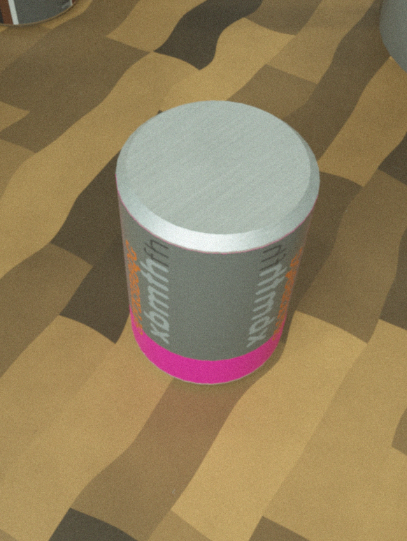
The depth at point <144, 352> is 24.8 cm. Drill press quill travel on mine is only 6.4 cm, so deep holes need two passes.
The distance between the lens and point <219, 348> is 22.2 cm.
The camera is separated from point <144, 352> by 24.8 cm.
